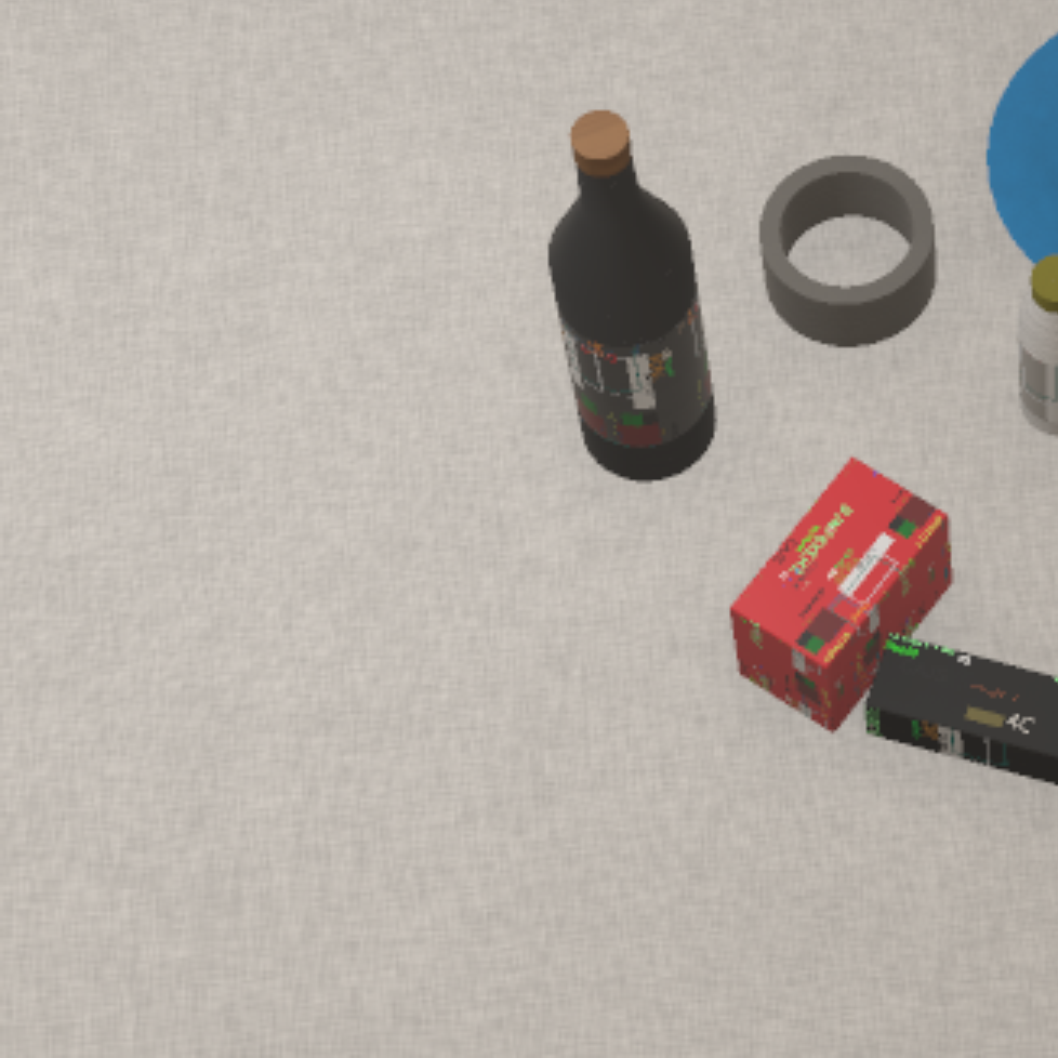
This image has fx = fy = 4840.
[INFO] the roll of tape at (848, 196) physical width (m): 0.1
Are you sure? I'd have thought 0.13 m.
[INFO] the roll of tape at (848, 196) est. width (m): 0.1
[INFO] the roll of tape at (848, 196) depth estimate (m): 2.78
